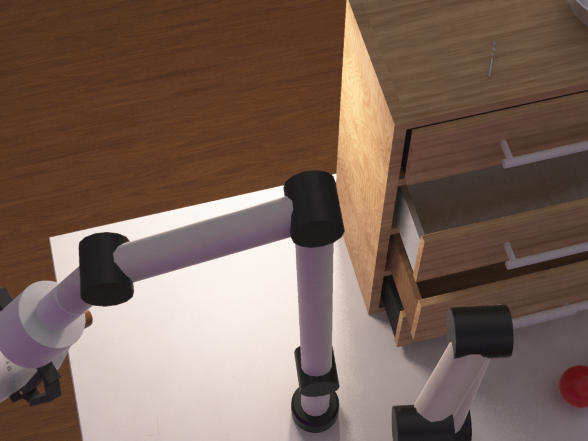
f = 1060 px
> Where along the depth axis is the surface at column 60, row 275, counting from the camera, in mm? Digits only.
1687
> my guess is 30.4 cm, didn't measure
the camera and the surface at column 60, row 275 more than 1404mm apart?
yes
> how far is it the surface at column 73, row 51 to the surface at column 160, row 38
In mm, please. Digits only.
252
